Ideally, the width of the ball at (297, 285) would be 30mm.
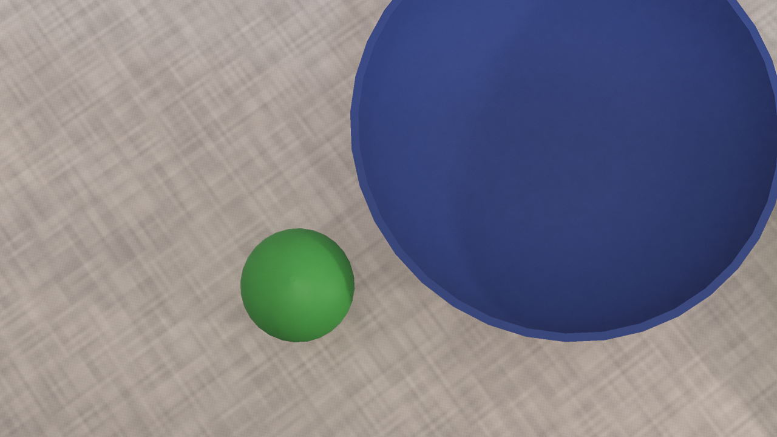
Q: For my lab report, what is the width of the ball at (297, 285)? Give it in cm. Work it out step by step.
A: Distance ~ 36.1 cm
Opposite edges: (240, 285), (354, 285)
Apparent size = 354 - 240 = 114 px
Focal length ~ 990 px
Real size = distance * apparent size / focal length = 36.1 * 114 / 990 = 4.2 cm
